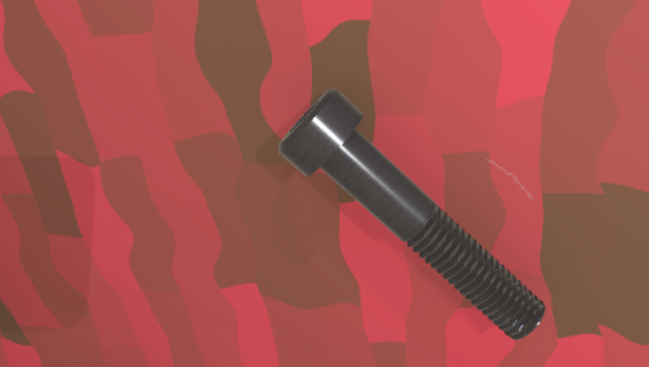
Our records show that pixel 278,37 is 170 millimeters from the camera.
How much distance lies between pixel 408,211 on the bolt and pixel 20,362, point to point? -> 169 millimeters
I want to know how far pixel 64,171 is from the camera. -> 213 millimeters
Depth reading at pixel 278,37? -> 170 millimeters
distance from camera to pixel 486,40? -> 154 millimeters
